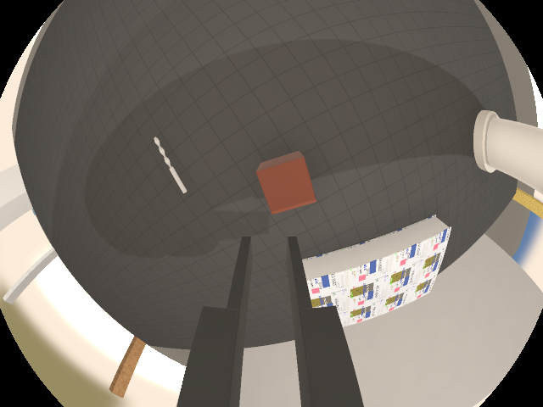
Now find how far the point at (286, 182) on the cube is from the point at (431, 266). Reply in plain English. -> The direct distance between the point at (286, 182) on the cube and the point at (431, 266) works out to 221 mm.
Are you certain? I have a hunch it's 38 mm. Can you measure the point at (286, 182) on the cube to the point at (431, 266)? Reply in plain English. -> As the crow flies, the point at (286, 182) on the cube to the point at (431, 266) is 221 mm.
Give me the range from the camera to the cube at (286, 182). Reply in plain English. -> The range from the camera to the cube at (286, 182) is 125 mm.
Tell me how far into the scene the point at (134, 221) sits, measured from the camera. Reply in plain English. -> Along the camera's viewing axis, the point at (134, 221) is 188 mm out.
